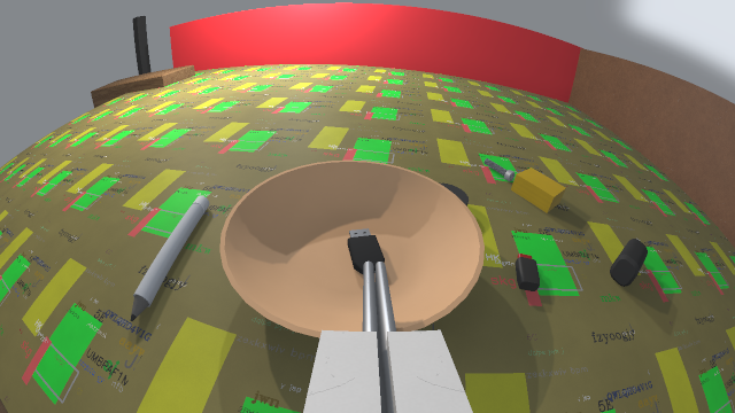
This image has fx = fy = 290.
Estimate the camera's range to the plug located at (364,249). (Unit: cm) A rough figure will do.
18 cm
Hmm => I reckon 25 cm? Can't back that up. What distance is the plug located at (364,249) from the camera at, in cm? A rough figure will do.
18 cm
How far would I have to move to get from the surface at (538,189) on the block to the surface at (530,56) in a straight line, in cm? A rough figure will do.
92 cm
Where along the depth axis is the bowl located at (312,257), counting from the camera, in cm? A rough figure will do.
19 cm
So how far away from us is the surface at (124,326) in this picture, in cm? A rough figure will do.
12 cm
